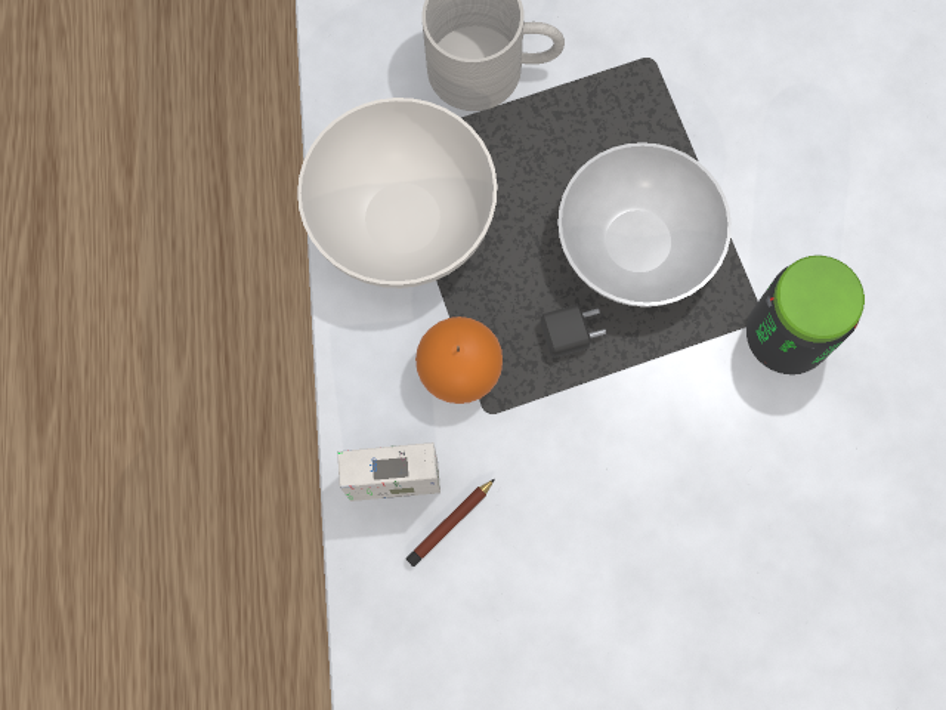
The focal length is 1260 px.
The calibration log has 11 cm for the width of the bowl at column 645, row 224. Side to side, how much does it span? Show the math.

True span = 11.0 cm (your figure)
So the width is 11.0 cm.
